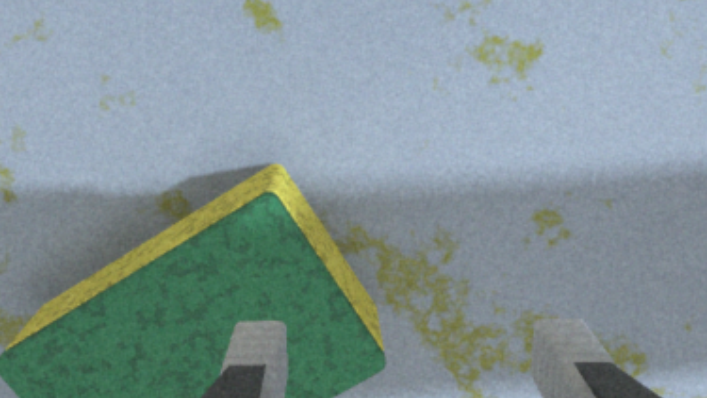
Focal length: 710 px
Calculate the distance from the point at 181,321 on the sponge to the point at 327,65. 0.09 metres
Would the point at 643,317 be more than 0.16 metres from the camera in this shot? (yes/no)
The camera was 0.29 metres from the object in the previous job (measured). yes
